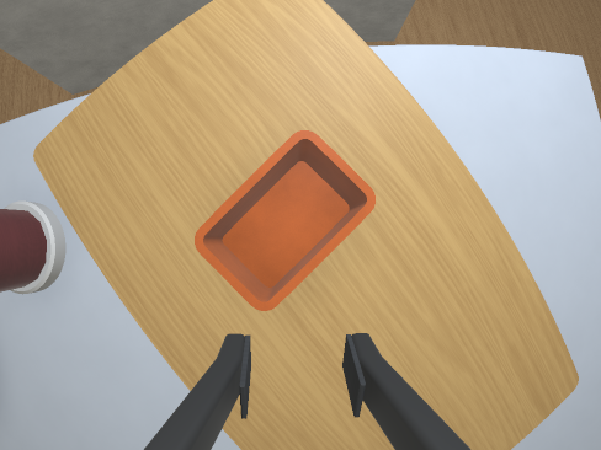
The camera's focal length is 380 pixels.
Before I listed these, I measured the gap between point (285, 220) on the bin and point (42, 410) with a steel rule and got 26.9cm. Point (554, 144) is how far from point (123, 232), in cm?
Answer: 35.5
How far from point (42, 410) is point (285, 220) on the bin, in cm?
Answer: 26.9
